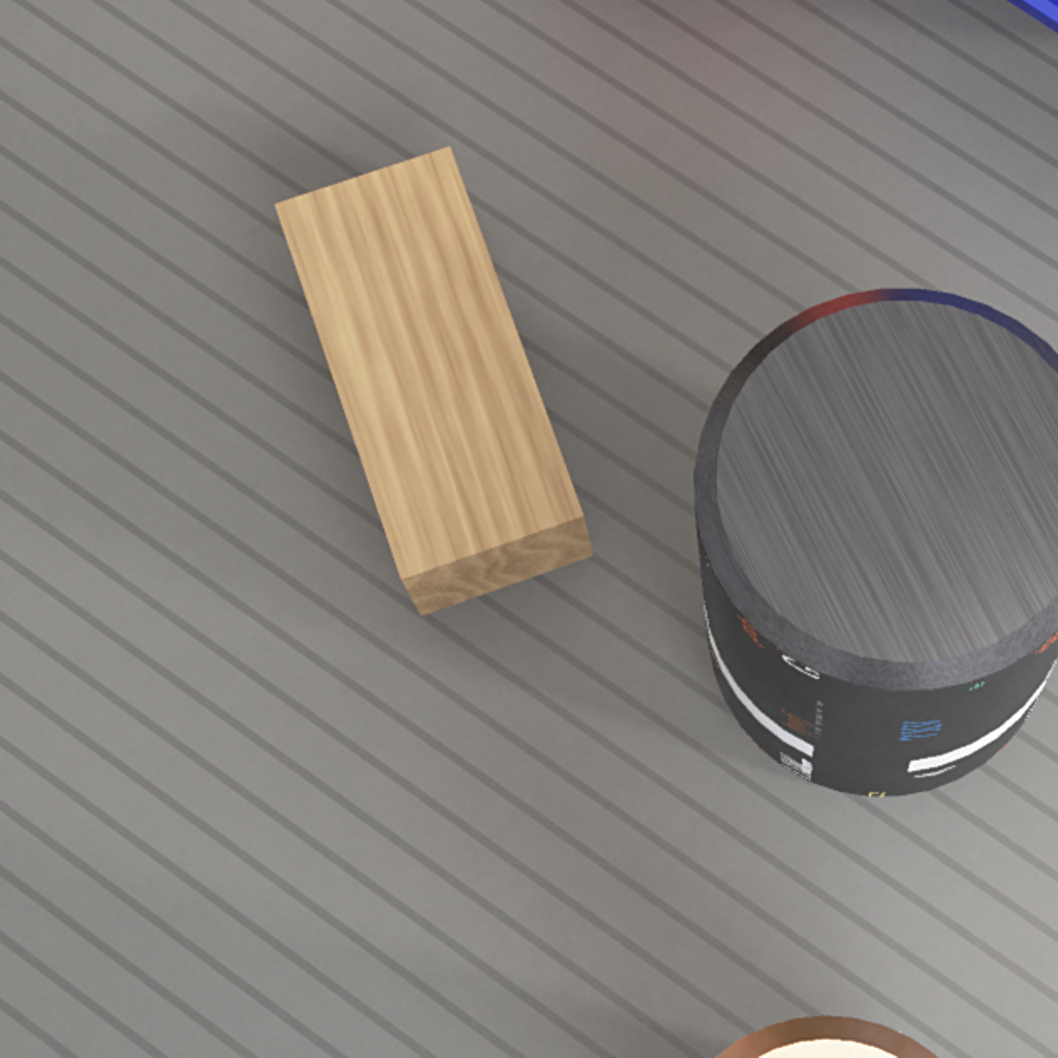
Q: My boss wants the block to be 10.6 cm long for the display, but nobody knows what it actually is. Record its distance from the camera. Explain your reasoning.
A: Real size: about 9.4 cm
Opposite edges: (365, 175), (505, 586)
Apparent size = sqrt((505 - 365)^2 + (586 - 175)^2) = 434 px
Focal length: about 2440 px
Distance = focal length * real size / apparent size = 2440 * 9.4 / 434 = 52.8 cm
